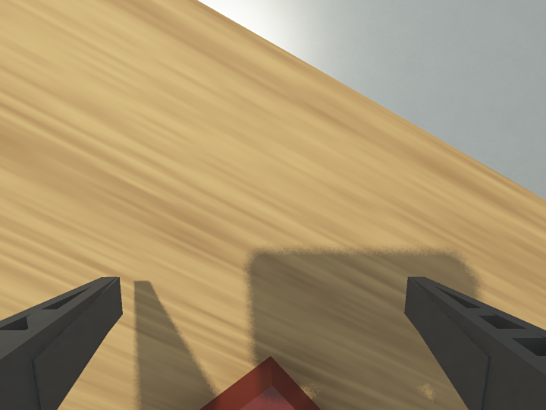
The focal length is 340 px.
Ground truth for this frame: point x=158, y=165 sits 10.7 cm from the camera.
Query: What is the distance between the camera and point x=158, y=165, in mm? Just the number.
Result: 107
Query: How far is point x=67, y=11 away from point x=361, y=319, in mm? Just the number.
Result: 133
